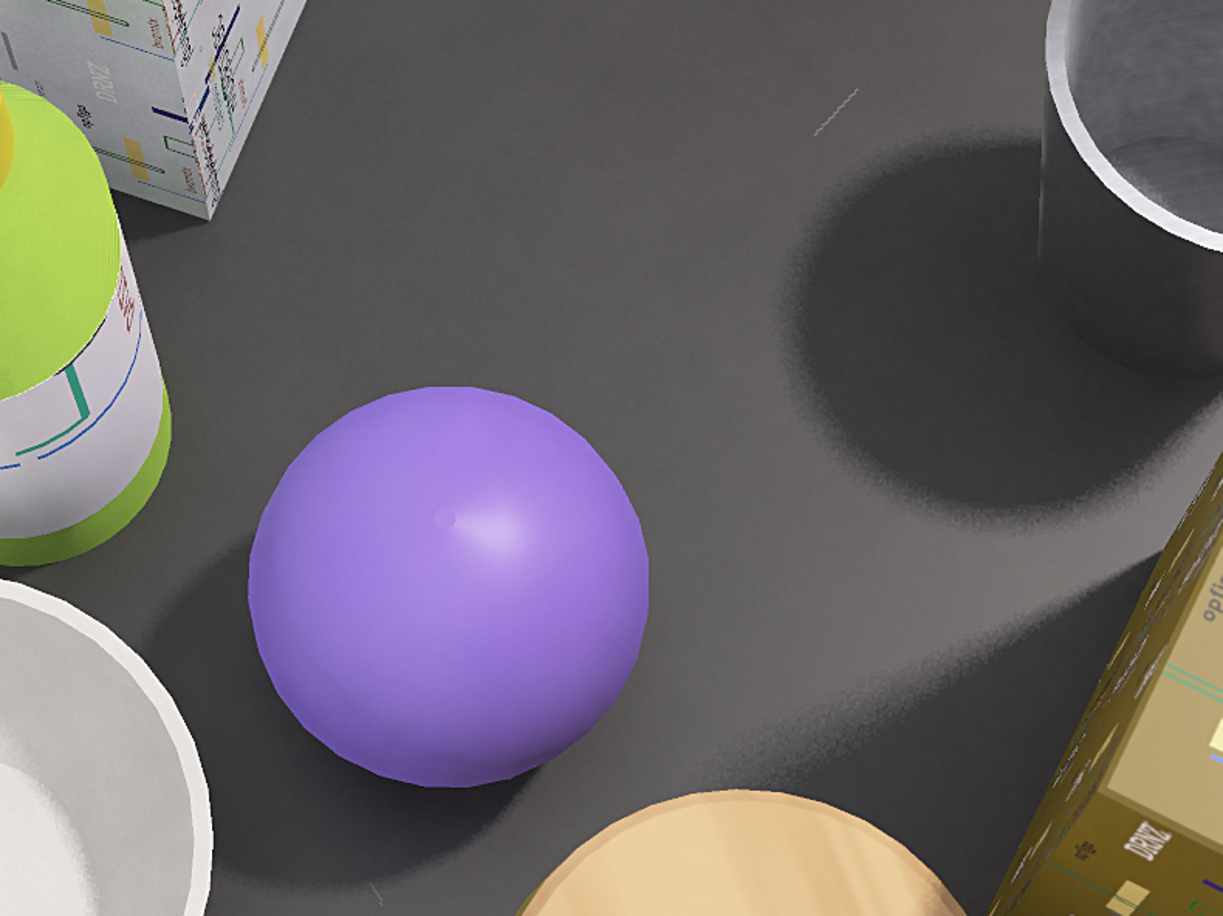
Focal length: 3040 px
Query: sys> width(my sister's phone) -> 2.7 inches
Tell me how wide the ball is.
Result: 2.5 inches
